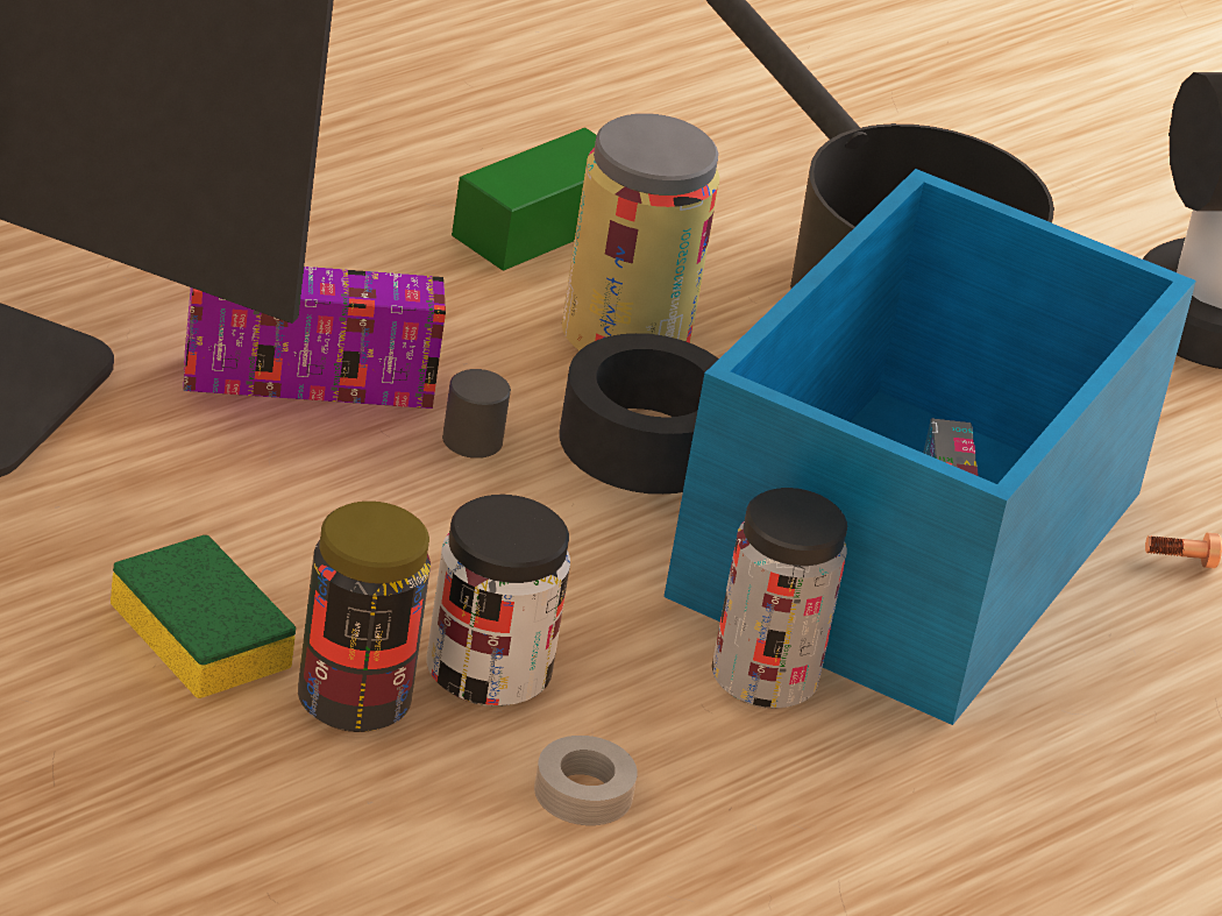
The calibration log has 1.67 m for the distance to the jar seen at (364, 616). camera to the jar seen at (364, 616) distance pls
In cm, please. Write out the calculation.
Depth ~ 167.0 cm (from the question)
Answer: 167.0 cm
